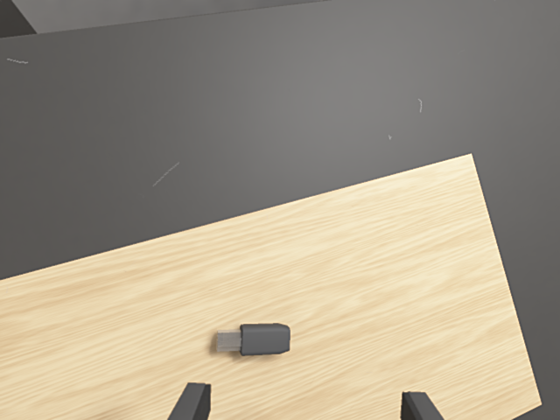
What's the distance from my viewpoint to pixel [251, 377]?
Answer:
roughly 0.239 m
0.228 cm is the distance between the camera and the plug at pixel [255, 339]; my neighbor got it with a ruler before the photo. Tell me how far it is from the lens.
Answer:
About 0.228 m, going by the photo. Is 0.228 cm a typo?
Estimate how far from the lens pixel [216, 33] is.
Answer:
roughly 0.25 m
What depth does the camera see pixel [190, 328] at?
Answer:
roughly 0.232 m
